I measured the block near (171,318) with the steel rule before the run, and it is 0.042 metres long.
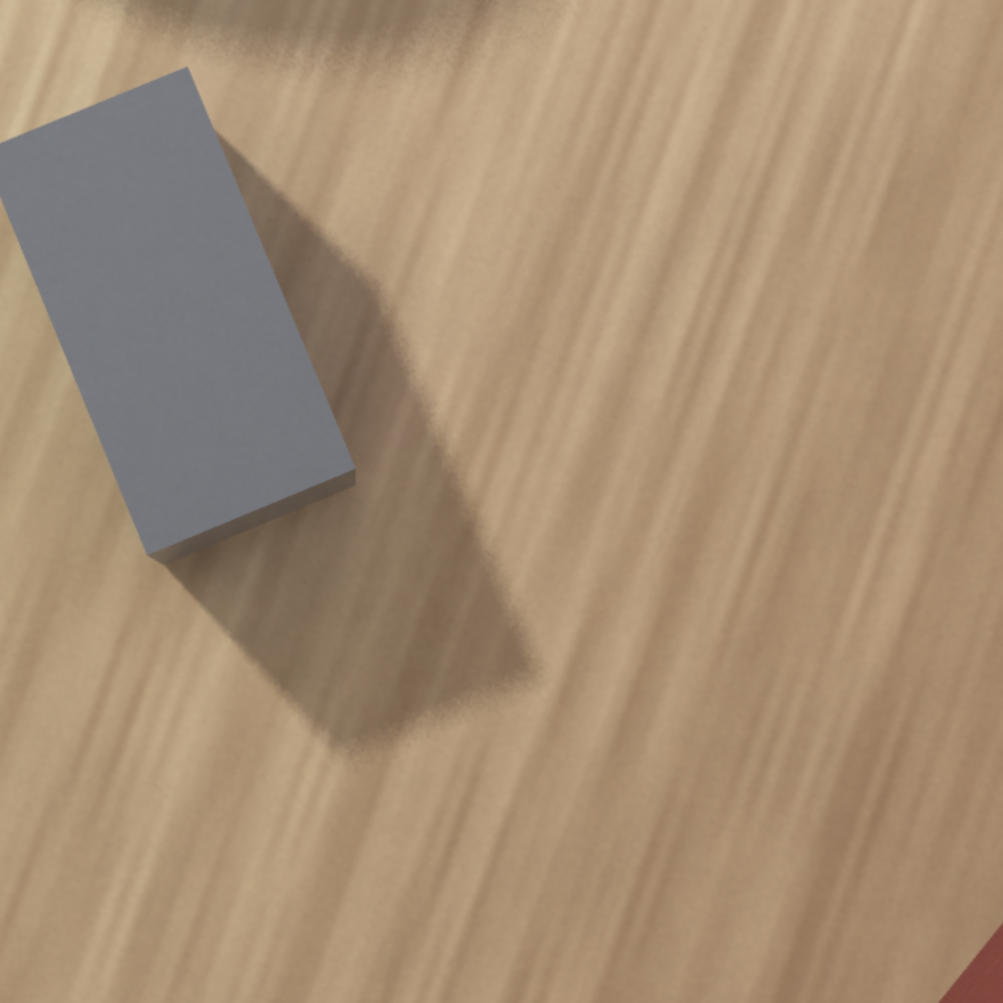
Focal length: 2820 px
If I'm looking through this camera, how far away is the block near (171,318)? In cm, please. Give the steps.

Actual span ≈ 4.2 cm (given)
Endpoints: (84, 109), (256, 525)
Span in the image = √((256 - 84)² + (525 - 109)²) = 450 px
Distance from the camera = focal length · actual span / span in the image = 2820 · 4.2 / 450 = 26.3 cm
